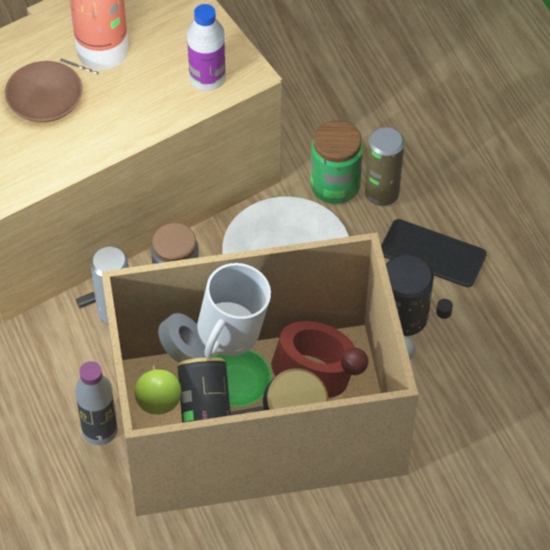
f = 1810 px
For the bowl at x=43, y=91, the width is 0.11 m.
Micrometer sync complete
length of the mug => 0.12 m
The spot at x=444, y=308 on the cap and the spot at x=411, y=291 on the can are 0.11 m apart.
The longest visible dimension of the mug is 0.12 m.
